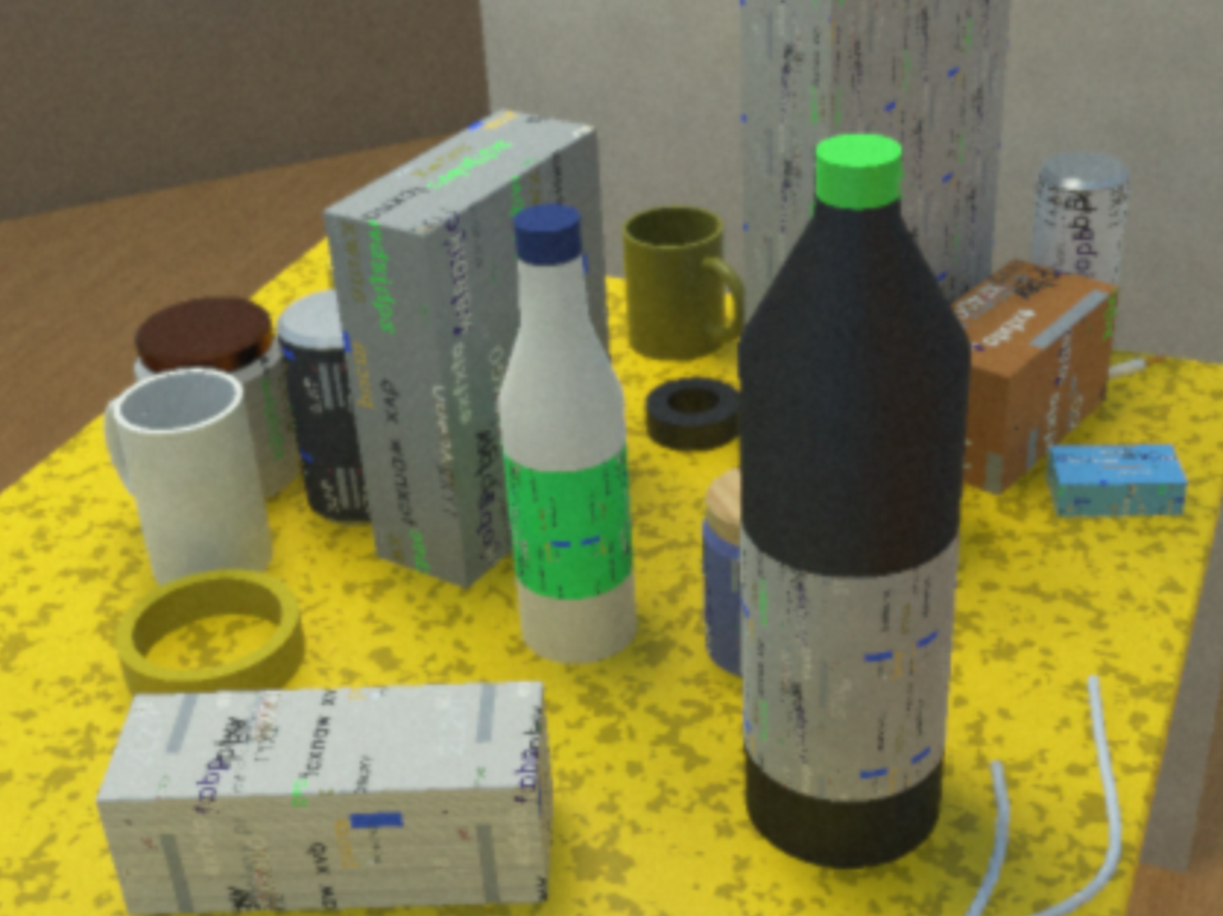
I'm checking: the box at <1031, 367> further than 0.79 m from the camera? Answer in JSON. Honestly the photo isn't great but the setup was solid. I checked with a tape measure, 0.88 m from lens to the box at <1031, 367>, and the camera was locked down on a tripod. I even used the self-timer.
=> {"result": true}
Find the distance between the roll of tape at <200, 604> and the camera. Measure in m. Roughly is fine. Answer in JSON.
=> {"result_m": 0.84}
